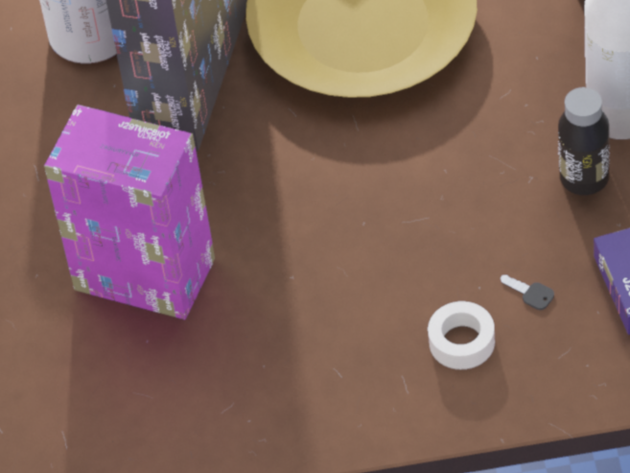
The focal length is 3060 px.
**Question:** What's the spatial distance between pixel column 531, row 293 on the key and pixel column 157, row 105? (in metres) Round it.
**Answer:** 0.4

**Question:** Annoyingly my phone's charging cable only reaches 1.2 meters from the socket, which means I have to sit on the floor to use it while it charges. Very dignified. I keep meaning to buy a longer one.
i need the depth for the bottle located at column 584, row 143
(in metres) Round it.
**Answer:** 2.5

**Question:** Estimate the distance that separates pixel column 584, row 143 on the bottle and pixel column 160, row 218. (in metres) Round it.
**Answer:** 0.4

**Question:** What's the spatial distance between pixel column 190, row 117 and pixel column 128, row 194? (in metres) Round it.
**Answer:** 0.2

